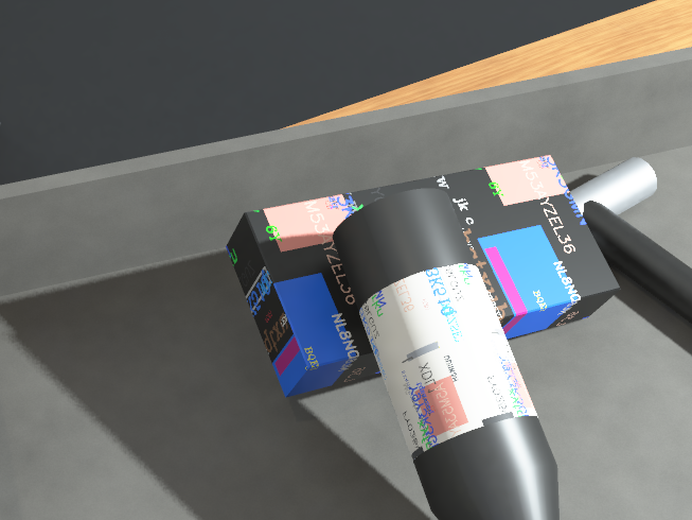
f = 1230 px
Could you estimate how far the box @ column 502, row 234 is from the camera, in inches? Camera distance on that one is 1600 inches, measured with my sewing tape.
About 26.1 inches, going by the photo. Is 1600 inches a typo?
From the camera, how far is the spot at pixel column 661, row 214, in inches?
30.3 inches
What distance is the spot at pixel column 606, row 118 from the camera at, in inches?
30.6 inches
